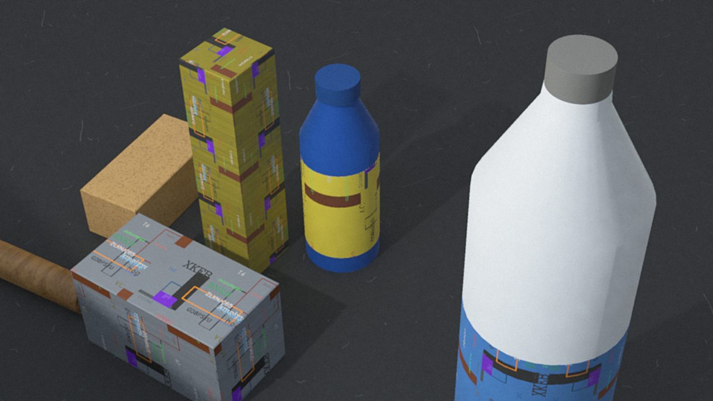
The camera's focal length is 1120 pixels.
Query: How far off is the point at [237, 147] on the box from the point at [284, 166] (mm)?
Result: About 183 millimeters
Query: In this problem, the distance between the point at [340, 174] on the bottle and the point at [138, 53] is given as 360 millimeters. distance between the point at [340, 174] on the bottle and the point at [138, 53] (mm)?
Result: 360 millimeters
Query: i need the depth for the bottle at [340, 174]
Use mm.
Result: About 769 millimeters
